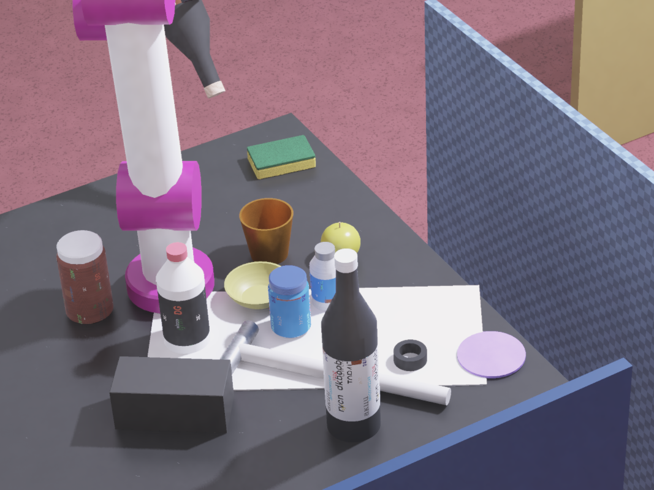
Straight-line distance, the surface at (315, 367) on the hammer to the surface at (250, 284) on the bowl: 0.24 m.
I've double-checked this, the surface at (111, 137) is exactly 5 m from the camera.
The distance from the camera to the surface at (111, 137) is 5 m.
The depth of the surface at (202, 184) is 3.3 m.
